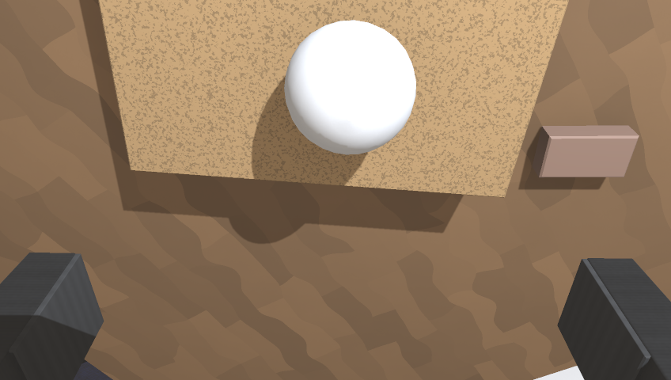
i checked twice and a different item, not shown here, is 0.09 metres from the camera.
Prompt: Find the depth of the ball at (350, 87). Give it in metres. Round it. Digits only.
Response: 0.18

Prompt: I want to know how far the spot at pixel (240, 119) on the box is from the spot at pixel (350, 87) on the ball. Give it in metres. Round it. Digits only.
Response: 0.09

